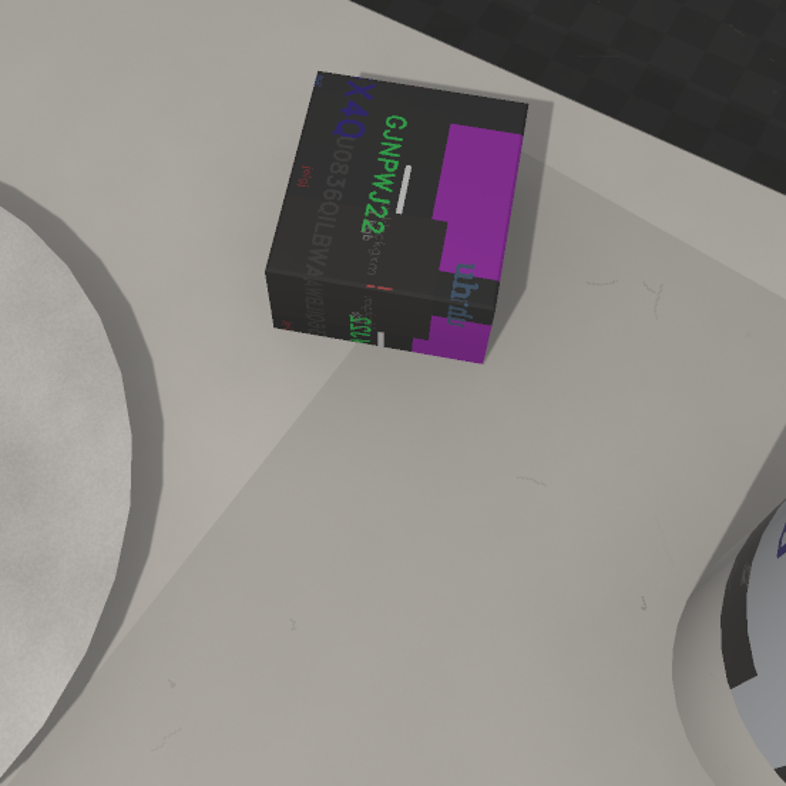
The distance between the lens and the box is 28 cm.
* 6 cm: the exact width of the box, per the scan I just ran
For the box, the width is 6 cm.
